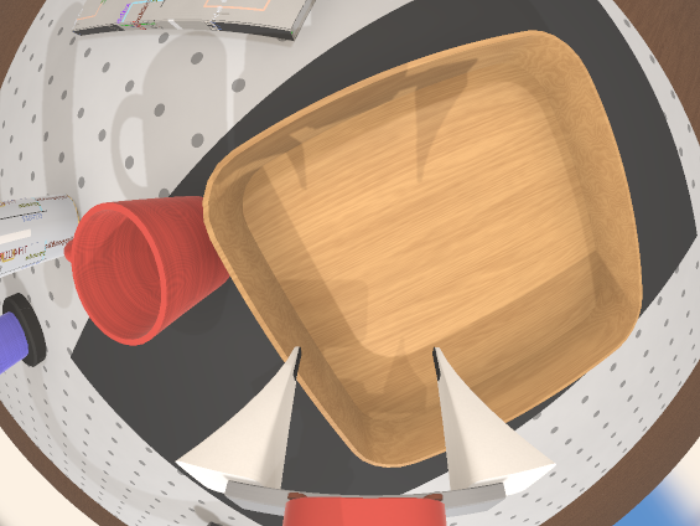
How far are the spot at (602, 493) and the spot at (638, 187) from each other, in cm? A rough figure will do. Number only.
273
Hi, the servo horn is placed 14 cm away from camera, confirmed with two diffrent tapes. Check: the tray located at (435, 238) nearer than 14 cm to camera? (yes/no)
no
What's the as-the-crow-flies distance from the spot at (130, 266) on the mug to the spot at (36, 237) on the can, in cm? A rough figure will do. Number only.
10
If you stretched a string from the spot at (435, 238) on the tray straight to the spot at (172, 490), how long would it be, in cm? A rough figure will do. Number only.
41
